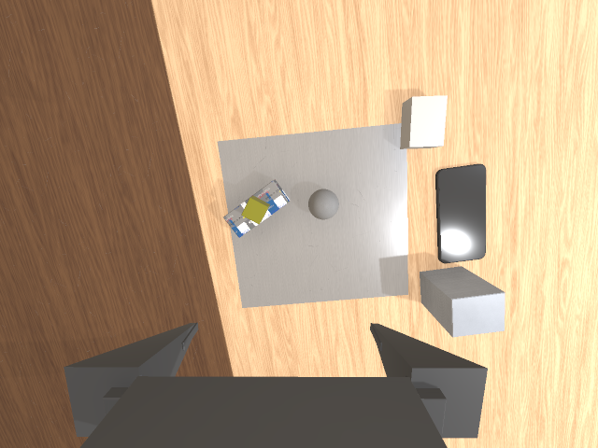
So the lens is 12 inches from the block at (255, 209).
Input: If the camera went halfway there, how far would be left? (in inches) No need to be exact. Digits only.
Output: 6
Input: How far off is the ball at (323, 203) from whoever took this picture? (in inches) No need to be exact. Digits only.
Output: 13
